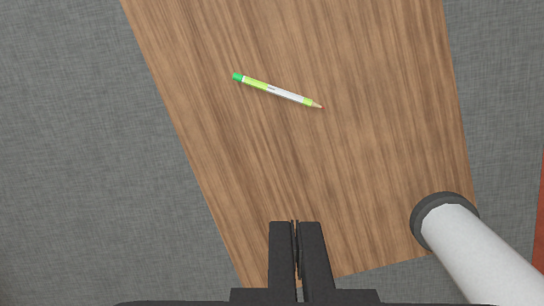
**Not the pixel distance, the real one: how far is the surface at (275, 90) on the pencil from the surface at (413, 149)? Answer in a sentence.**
Measured point to point, the surface at (275, 90) on the pencil and the surface at (413, 149) are 0.202 m apart.

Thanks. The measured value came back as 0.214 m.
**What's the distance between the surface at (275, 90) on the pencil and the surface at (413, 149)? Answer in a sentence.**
The segment joining the surface at (275, 90) on the pencil and the surface at (413, 149) has a length of 0.214 m.

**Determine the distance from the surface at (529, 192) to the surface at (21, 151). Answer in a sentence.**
A string stretched from the surface at (529, 192) to the surface at (21, 151) would measure 0.757 m.

